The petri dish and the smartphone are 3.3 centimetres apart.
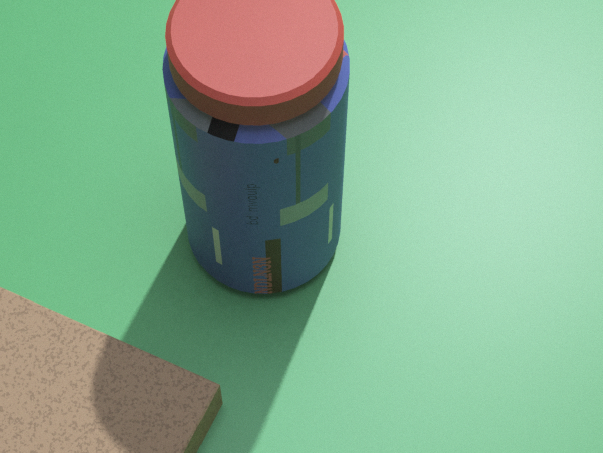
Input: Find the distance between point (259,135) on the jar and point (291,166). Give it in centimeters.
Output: 2.2
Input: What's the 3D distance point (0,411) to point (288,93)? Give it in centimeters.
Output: 16.9
